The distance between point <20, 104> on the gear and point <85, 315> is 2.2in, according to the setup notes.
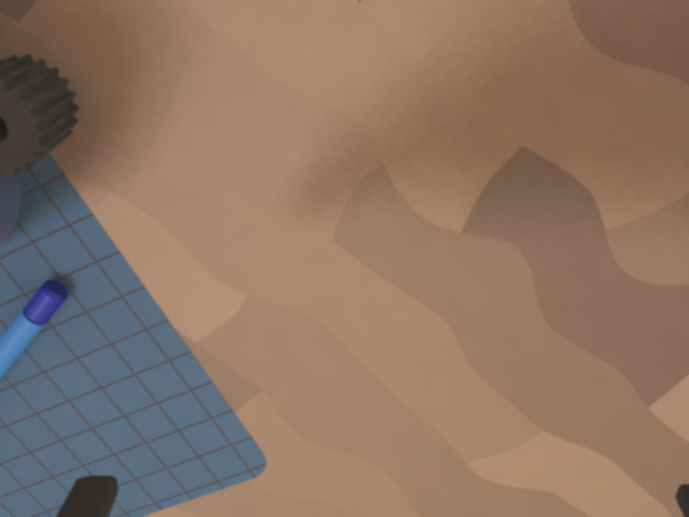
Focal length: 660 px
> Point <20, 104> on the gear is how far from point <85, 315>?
2.2in
